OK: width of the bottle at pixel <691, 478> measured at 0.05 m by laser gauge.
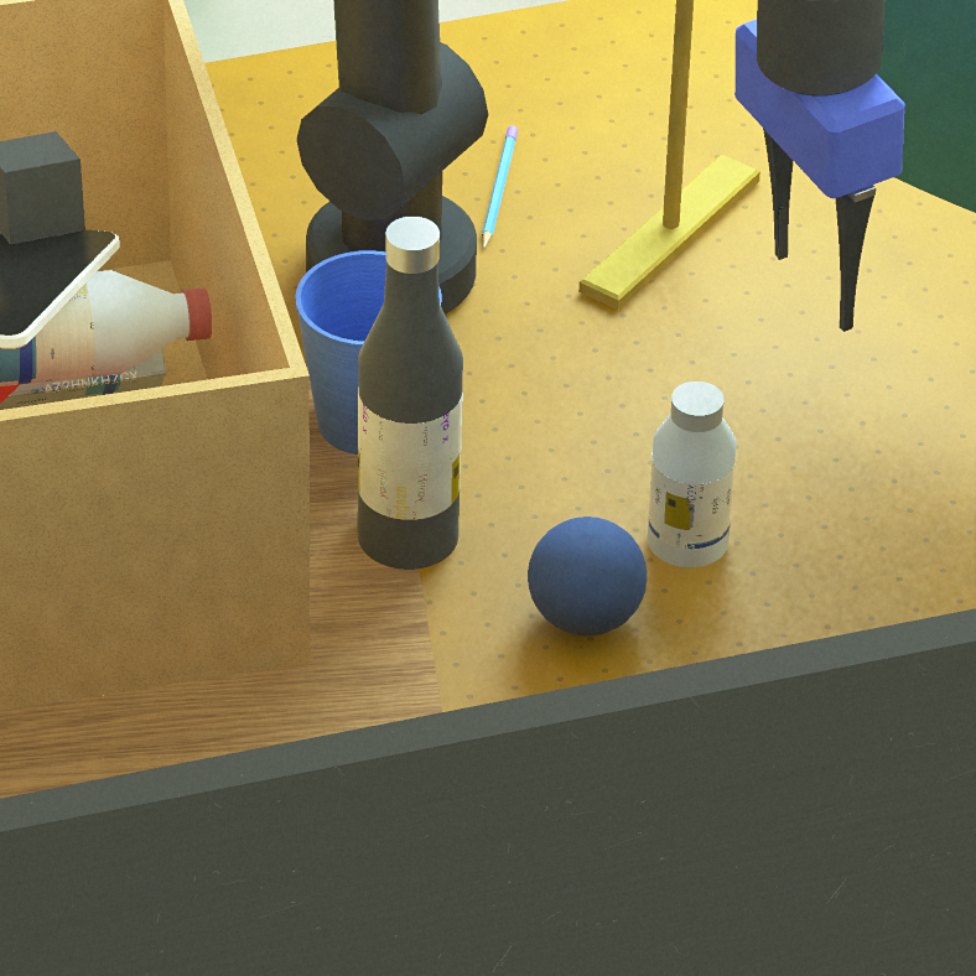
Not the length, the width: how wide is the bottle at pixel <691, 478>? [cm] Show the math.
True size = 5.0 cm (given)
So the width is 5.0 cm.
